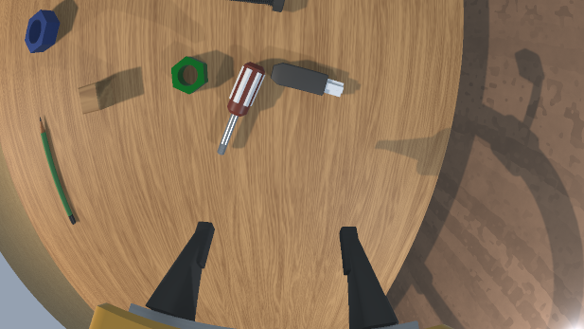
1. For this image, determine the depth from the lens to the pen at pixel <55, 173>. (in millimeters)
163 millimetres
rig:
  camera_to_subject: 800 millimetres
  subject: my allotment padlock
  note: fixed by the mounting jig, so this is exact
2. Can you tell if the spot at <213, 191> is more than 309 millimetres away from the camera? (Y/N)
N
